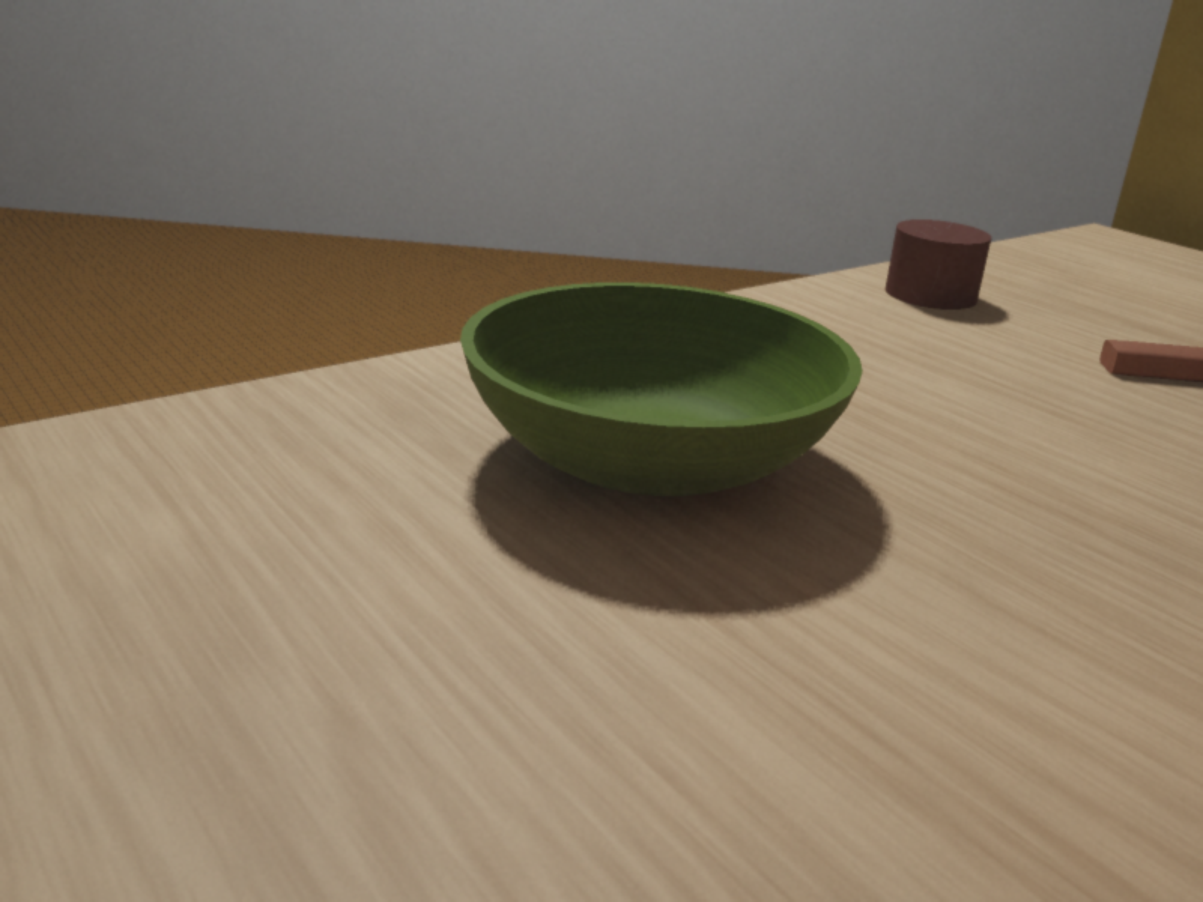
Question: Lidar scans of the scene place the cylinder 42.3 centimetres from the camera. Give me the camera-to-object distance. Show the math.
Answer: Distance: about 42.3 cm (as stated)
There's nothing to calculate: the depth is 42.3 cm.
